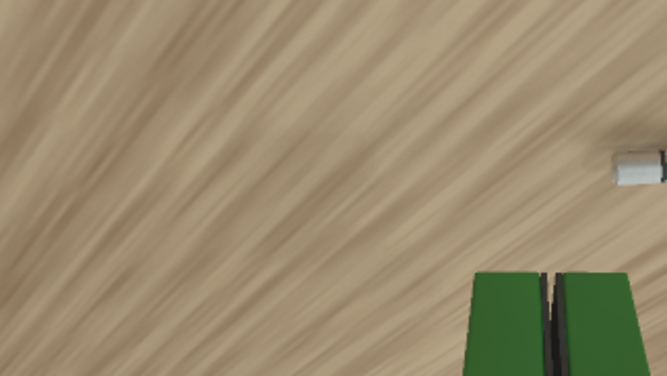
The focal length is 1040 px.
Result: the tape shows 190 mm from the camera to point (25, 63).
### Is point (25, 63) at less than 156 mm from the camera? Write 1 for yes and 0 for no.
0

